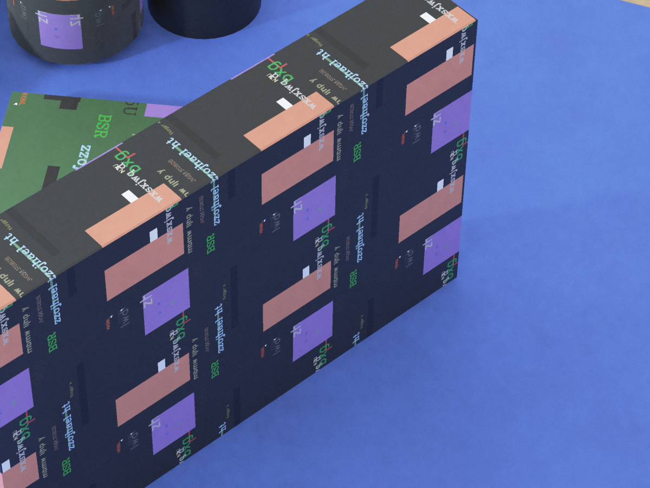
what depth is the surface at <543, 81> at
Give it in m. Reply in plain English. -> The depth of the surface at <543, 81> is 1.5 m.
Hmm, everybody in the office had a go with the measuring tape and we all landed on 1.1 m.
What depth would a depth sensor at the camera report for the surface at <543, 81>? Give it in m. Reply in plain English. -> Along the camera's viewing axis, the surface at <543, 81> is 1.1 m out.
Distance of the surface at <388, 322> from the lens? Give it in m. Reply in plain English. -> Along the camera's viewing axis, the surface at <388, 322> is 1 m out.
